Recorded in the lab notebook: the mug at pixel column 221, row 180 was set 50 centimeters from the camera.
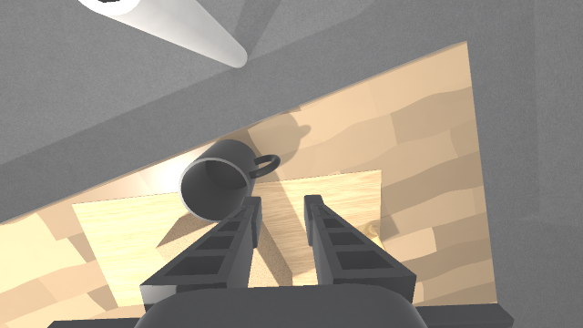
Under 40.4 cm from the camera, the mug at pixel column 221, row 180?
No.
